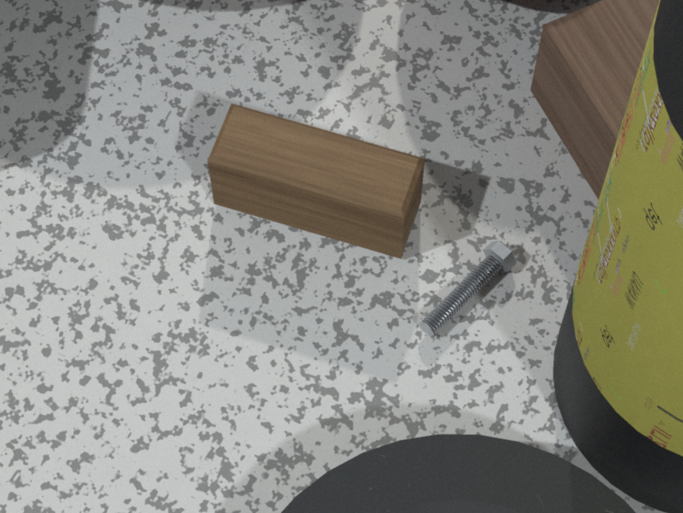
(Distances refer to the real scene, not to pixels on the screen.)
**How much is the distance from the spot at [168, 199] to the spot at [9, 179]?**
~4.4 centimeters

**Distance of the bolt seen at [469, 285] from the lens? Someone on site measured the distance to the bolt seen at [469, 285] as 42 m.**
Roughly 42.1 centimeters. The 42 m figure must have the wrong number or unit.

